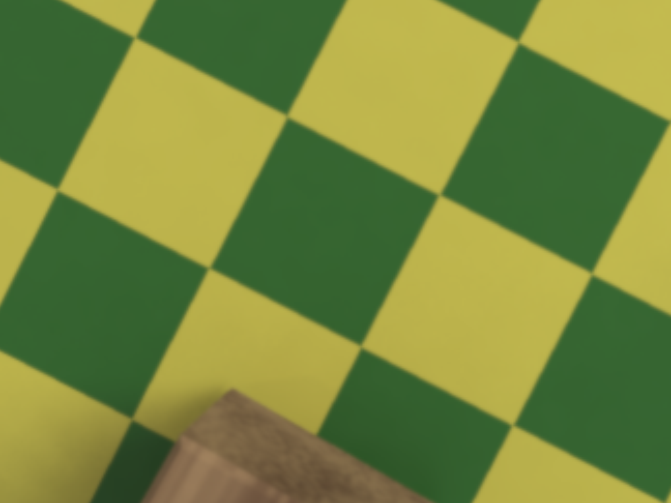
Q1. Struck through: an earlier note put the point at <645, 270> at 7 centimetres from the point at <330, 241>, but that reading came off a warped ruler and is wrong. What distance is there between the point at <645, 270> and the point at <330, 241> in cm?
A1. Approx. 6 centimetres.

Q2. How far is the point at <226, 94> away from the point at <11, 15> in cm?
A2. Approx. 4.4 centimetres.

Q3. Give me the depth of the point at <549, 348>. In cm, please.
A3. Approx. 16.1 centimetres.

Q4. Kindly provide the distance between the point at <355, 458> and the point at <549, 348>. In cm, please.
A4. Approx. 4.3 centimetres.

